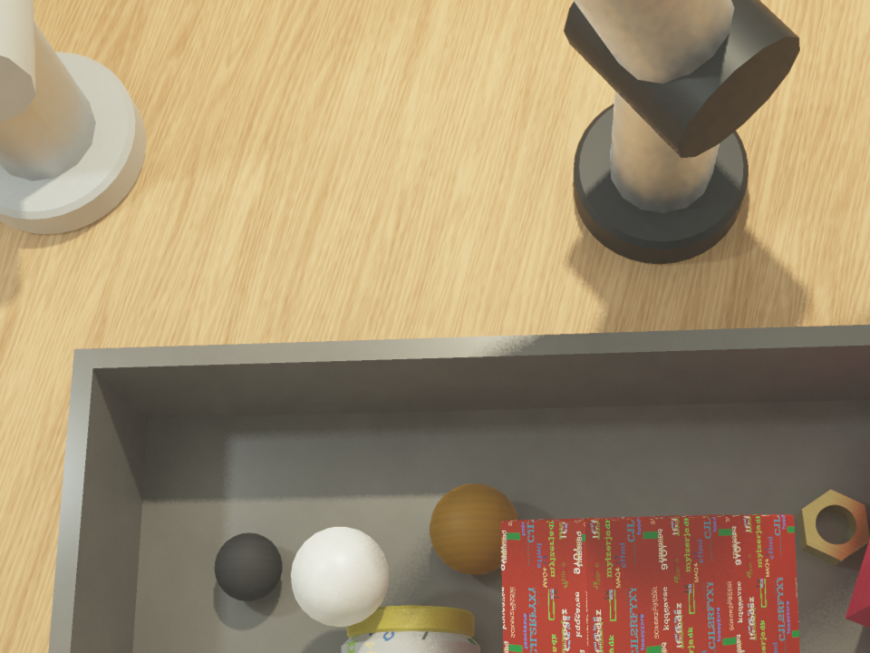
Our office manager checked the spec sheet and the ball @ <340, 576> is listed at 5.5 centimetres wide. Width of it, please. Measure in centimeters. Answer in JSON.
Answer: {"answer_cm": 5.5}
